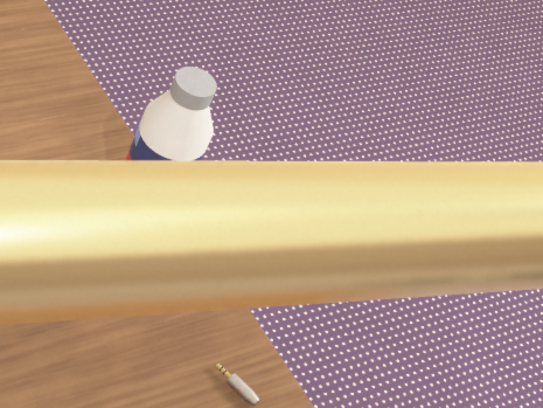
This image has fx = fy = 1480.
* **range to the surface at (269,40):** 272.8cm
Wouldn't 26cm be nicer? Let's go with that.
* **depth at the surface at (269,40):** 272.8cm
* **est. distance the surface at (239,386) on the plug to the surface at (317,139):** 159.3cm
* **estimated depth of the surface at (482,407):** 228.6cm
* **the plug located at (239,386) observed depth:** 101.1cm
